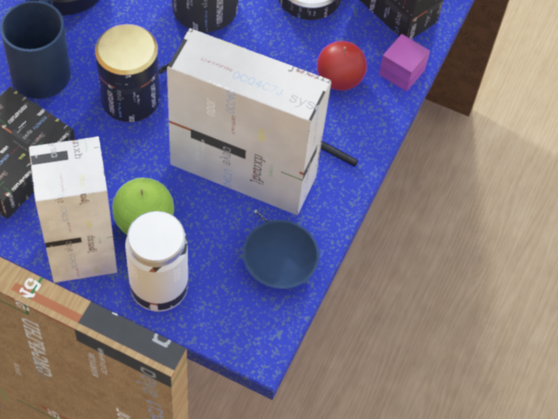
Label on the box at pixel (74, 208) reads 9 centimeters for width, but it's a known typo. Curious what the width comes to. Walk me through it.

Depth: about 127.2 cm
Opposite edges: (38, 215), (109, 204)
Span in pixels = sqrt((109 - 38)^2 + (215 - 204)^2) = 72 px
Focal length: about 1230 px
Real span = depth * span in pixels / focal length = 127.2 * 72 / 1230 = 7.4 cm
